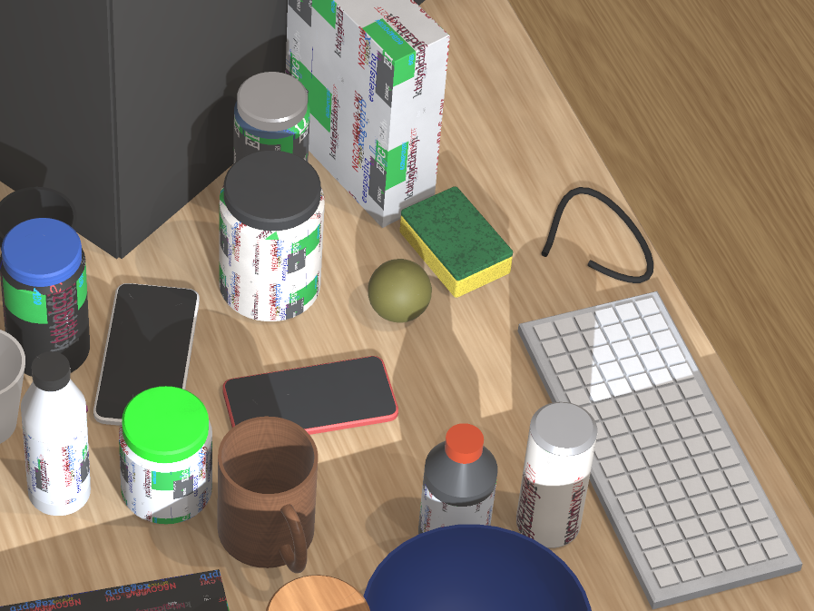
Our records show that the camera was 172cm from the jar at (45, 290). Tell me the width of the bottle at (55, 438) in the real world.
4cm

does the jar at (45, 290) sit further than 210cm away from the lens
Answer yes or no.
No

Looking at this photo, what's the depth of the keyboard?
It's 174cm away.

